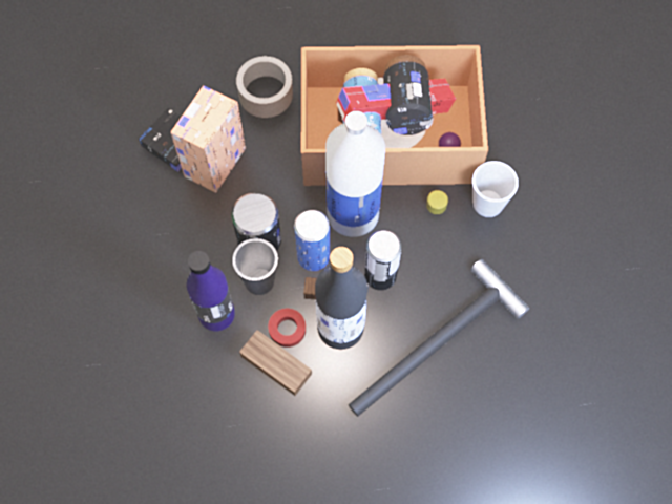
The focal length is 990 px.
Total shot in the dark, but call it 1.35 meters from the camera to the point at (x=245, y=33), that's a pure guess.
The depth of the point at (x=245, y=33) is 1.83 meters.
